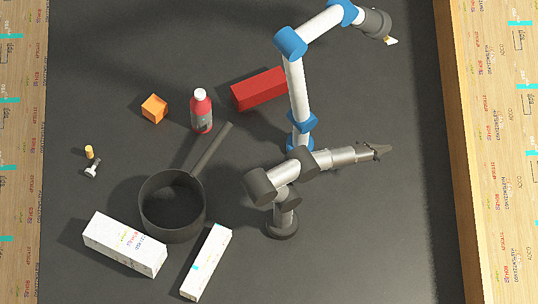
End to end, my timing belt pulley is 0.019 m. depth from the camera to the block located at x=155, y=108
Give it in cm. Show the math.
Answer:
True span ~ 6.0 cm
Opposite edges: (146, 101), (163, 116)
Span in pixels = sqrt((163 - 146)**2 + (116 - 101)**2) = 23 px
Focal length ~ 1350 px
Distance = focal length * true span / span in pixels = 1350 * 6.0 / 23 = 352.2 cm
